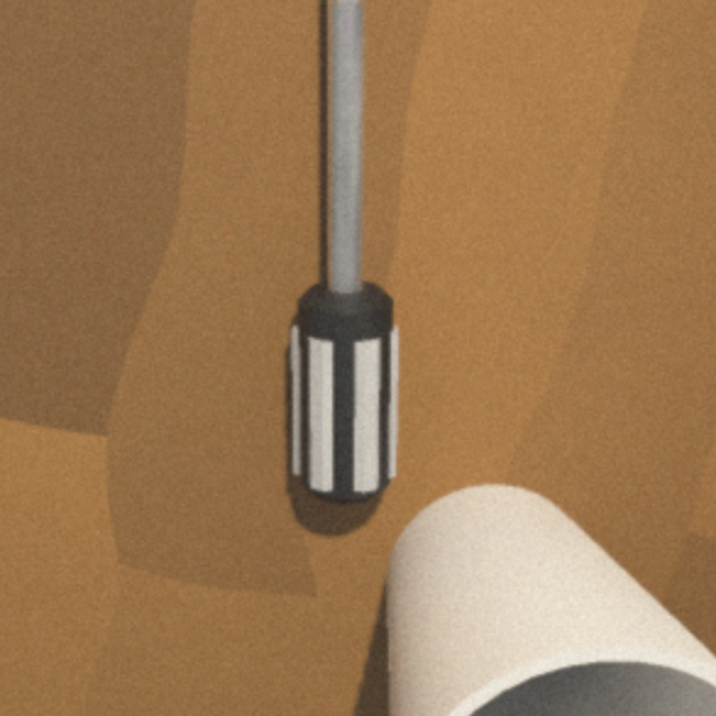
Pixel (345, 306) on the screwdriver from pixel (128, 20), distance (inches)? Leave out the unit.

3.3

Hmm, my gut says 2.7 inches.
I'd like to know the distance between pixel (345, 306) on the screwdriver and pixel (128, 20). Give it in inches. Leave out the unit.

3.3

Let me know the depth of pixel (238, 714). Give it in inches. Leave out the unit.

12.7

